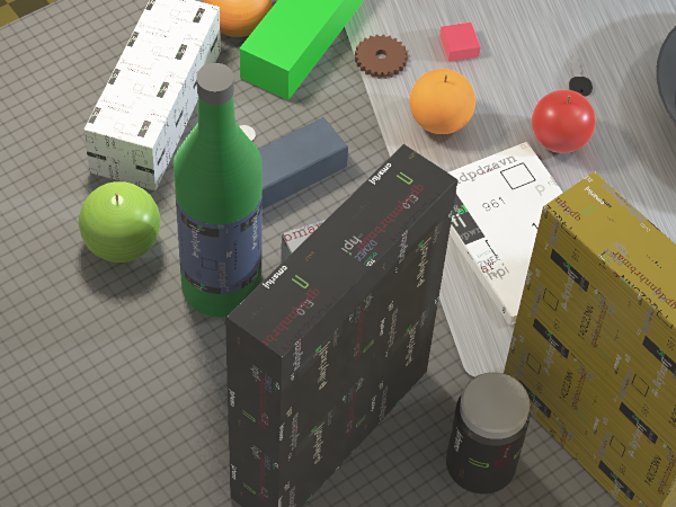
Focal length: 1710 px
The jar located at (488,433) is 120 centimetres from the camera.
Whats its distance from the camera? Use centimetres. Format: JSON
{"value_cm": 120}
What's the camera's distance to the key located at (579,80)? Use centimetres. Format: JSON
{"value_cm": 150}
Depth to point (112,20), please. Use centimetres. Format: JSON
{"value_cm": 153}
